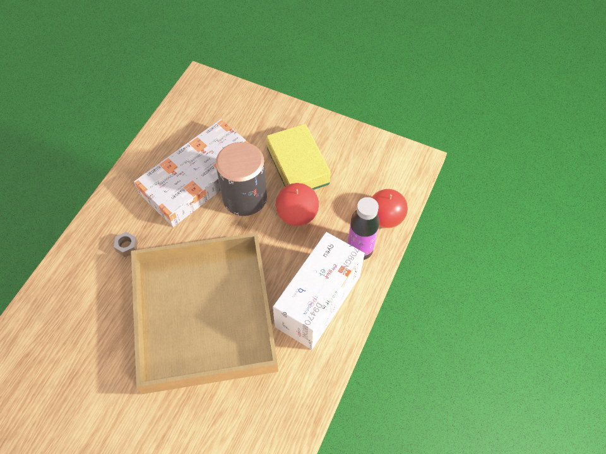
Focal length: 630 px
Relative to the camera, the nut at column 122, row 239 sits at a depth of 39 inches.
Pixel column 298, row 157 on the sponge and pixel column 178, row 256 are 10 inches apart.
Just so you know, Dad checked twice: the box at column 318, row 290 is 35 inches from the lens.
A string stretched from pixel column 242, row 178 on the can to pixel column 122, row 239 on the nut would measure 9 inches.
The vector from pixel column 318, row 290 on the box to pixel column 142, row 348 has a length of 11 inches.
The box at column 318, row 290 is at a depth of 35 inches.
